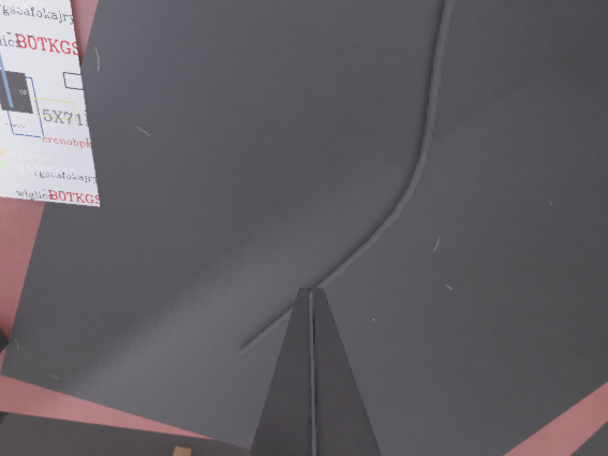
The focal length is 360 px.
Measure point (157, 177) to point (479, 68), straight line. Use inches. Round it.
roughly 6 inches
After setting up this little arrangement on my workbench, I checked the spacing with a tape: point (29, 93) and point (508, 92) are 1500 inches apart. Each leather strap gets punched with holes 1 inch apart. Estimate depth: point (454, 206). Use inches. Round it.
roughly 7 inches
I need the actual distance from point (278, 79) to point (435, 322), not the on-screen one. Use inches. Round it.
roughly 6 inches
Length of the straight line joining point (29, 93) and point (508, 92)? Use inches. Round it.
About 8 inches, going by the photo. Is 1500 inches a typo?
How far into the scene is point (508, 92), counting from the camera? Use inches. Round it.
roughly 6 inches
